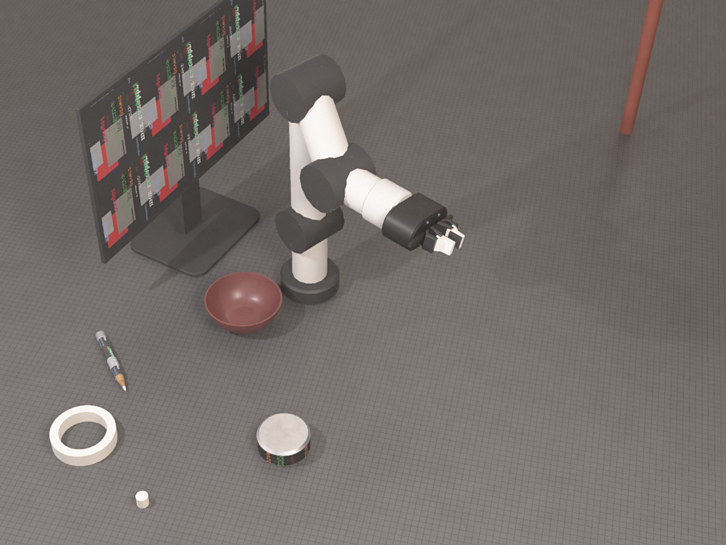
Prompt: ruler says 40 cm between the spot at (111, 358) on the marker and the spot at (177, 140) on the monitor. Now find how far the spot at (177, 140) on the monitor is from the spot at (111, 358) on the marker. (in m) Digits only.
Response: 0.4

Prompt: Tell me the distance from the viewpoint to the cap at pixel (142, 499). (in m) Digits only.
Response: 1.72

